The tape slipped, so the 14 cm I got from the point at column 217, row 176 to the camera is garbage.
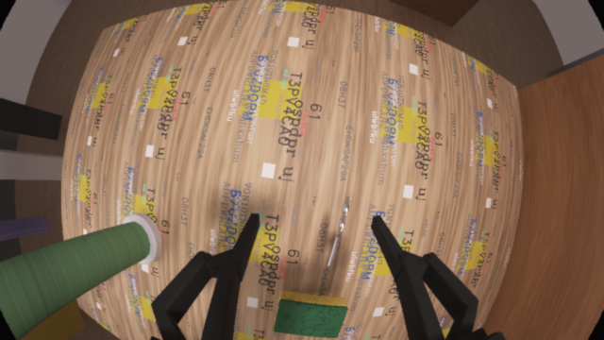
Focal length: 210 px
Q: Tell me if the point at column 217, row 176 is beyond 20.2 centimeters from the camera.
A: Yes
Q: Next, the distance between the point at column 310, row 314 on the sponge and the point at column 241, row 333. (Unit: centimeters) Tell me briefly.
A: Roughly 14.6 centimeters in a straight line.
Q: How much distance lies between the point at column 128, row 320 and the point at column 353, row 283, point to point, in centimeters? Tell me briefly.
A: Approximately 51.1 centimeters.
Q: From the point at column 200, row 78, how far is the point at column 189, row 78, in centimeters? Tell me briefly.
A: Around 2.3 centimeters.
